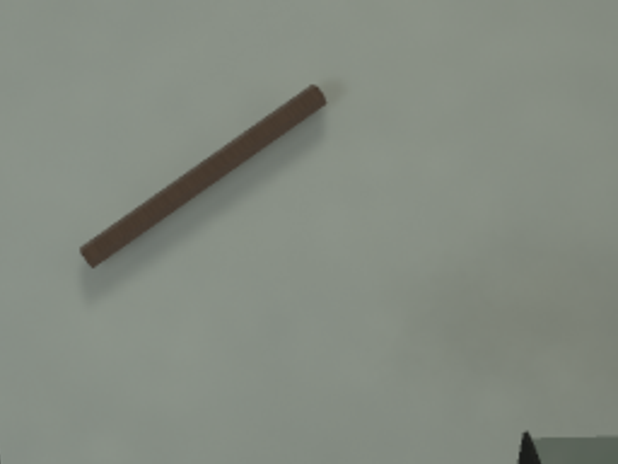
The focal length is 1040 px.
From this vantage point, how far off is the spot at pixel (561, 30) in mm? ~212 millimetres
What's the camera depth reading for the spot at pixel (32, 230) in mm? ~201 millimetres
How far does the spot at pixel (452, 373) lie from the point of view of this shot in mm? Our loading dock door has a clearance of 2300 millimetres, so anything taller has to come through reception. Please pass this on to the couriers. ~200 millimetres
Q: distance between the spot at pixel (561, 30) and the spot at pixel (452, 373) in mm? ~71 millimetres
